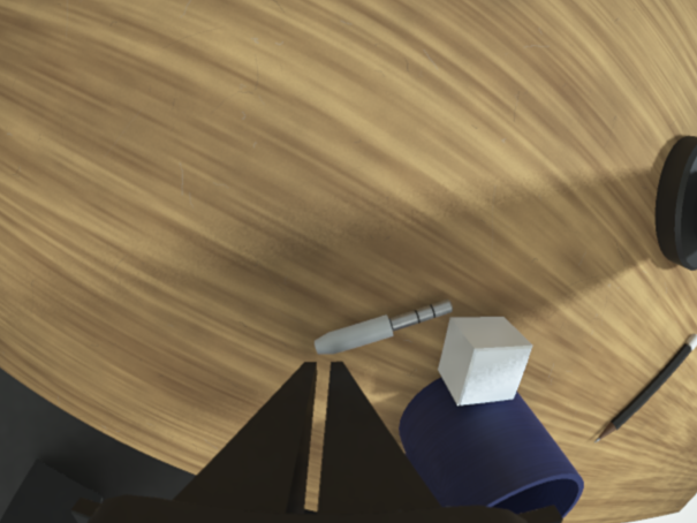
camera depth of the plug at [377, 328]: 156 mm.
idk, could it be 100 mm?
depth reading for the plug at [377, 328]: 156 mm.
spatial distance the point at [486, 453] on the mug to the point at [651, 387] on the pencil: 215 mm.
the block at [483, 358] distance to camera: 143 mm.
